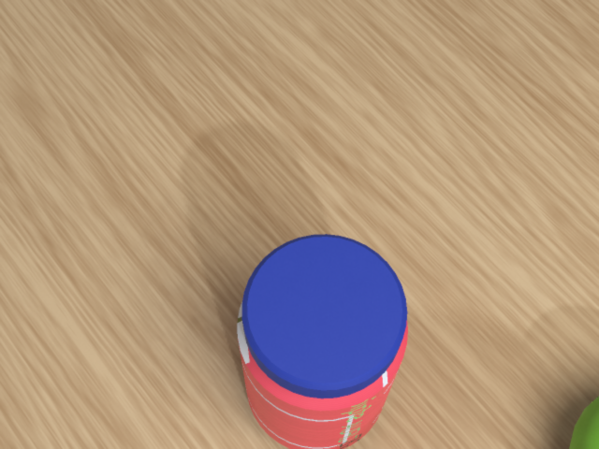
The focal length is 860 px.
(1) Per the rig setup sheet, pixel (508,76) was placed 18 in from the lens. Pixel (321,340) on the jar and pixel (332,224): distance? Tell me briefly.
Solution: It comes to 5.4 in.
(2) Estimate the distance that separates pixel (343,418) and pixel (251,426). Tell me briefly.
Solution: It comes to 3 in.
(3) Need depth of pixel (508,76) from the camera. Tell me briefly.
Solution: Depth: 18 in.
